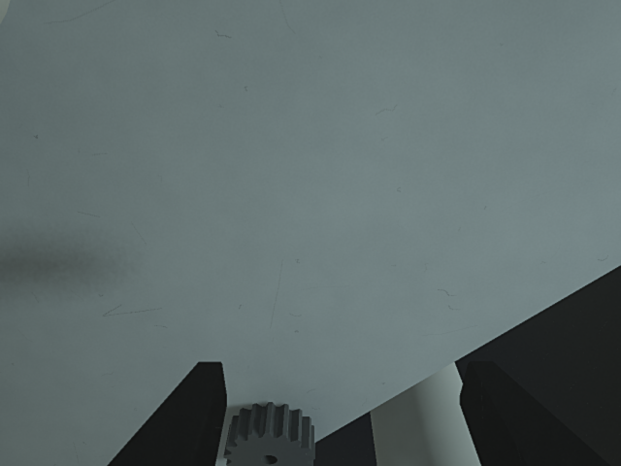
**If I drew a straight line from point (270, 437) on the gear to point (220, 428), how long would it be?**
12 cm

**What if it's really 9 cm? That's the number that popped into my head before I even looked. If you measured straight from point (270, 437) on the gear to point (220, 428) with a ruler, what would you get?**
12 cm

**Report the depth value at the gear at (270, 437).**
22 cm

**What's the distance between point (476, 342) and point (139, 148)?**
19 cm

